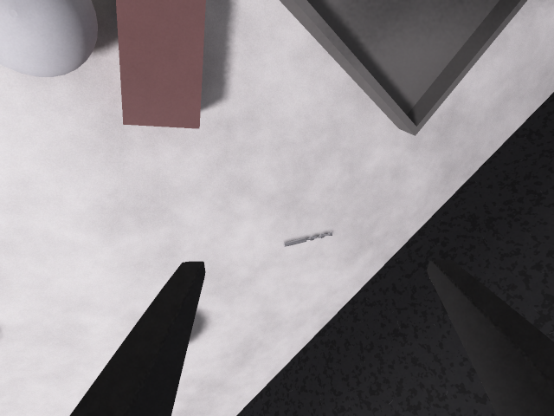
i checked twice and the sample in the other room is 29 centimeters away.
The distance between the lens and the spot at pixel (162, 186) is 25.1 centimeters.
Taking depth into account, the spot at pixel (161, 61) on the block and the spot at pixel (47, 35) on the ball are 5.3 centimeters apart.
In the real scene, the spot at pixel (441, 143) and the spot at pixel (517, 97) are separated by 9.8 centimeters, point to point.
